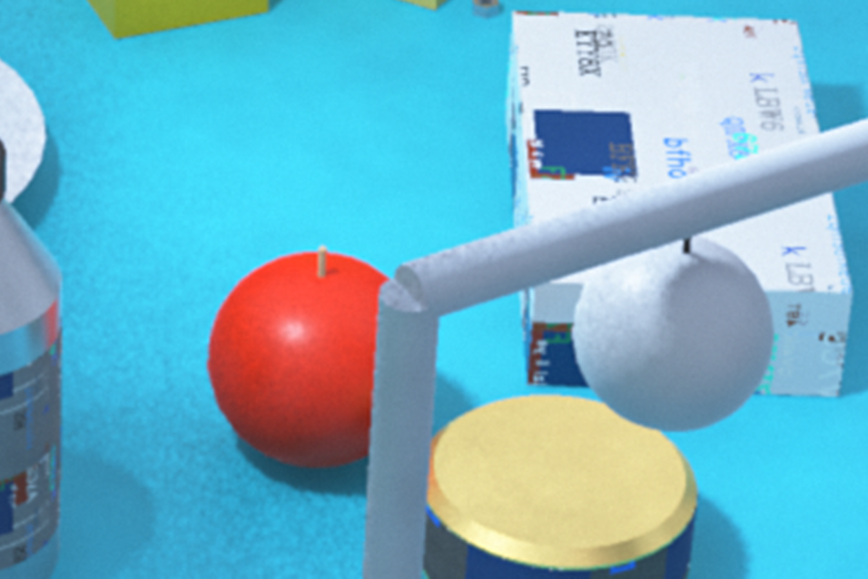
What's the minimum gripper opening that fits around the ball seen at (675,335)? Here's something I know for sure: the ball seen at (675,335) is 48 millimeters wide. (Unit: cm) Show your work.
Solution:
Actual size: about 4.8 cm, as given
So the width is 4.8 cm.
